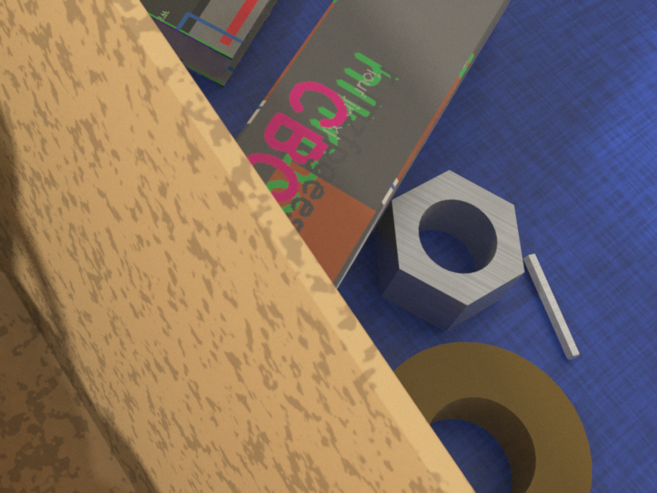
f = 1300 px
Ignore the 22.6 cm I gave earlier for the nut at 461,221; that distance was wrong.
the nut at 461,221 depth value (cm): 39.7
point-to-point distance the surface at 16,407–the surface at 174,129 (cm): 16.1
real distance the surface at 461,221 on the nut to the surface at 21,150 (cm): 15.2
